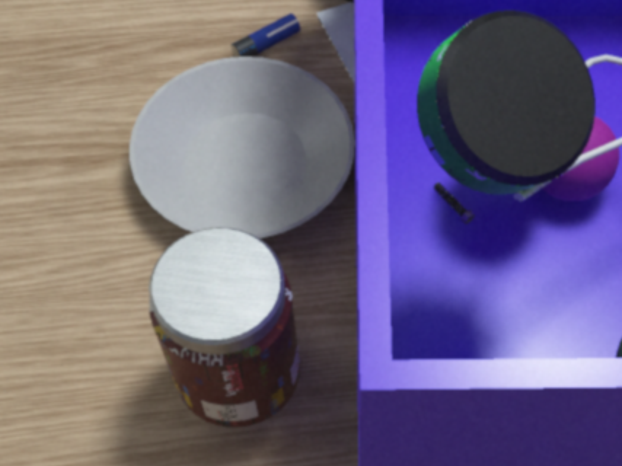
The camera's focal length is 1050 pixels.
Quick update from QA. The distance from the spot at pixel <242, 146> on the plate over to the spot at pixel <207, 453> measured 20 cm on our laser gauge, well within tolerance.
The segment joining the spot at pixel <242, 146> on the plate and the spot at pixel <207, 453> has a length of 20 cm.
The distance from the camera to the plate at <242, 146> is 66.7 cm.
